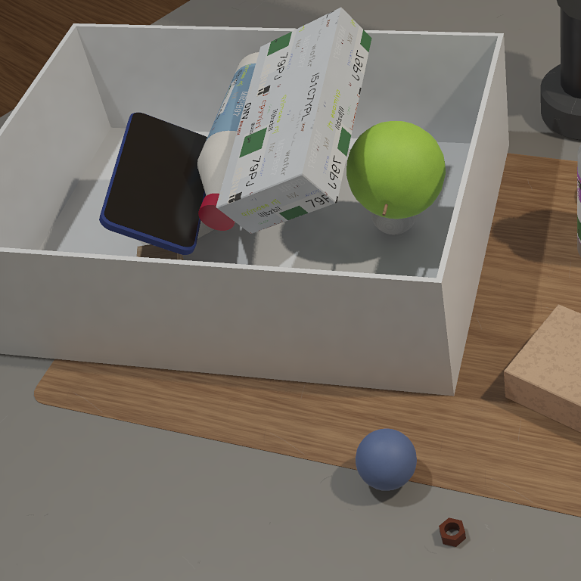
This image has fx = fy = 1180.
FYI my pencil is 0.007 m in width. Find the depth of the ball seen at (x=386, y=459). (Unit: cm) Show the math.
Real size ≈ 4.2 cm
Endpoints: (358, 445), (413, 473)
Size in pixels = √((413 − 358)² + (473 − 445)²) = 62 px
Distance = focal length × real size / size in pixels = 1180 × 4.2 / 62 = 79.9 cm
